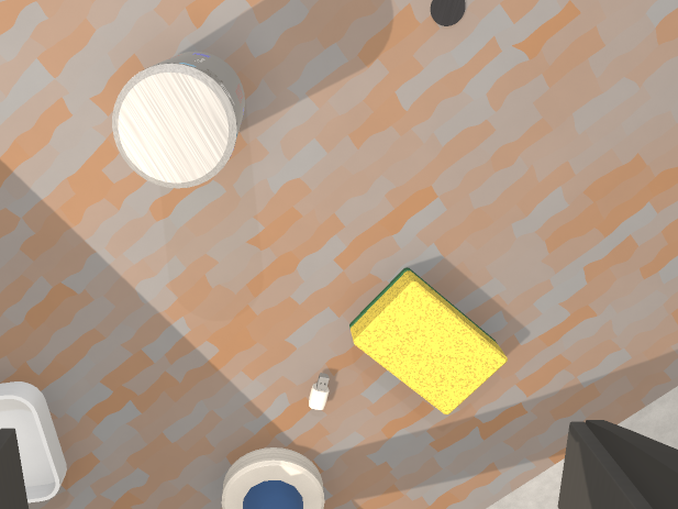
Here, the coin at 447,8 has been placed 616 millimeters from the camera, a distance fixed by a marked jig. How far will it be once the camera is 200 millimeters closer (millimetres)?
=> 416 millimeters.
